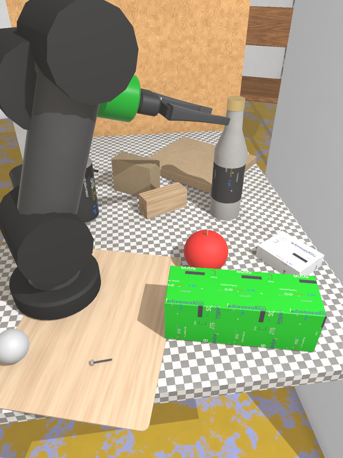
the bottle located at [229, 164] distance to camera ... 662 mm
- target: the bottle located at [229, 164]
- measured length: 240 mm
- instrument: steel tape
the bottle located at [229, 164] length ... 240 mm
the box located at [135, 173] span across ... 107 mm
